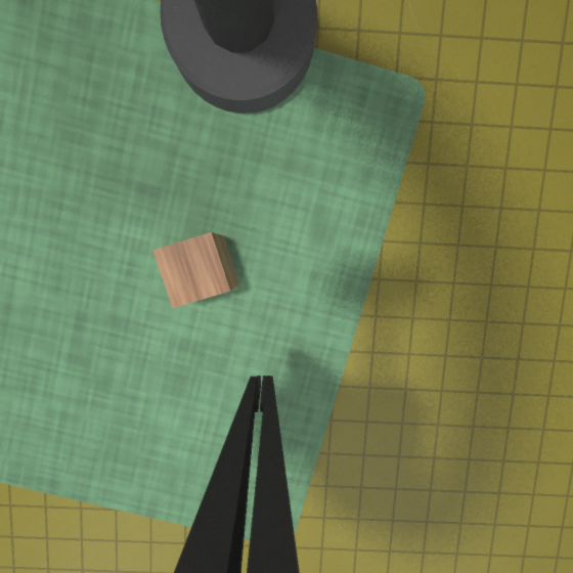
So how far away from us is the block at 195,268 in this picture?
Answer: I'd say 171 millimeters.
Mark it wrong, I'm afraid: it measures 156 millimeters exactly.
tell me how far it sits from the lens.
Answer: The answer is 156 millimeters.
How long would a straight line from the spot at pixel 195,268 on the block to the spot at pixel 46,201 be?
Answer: 109 millimeters
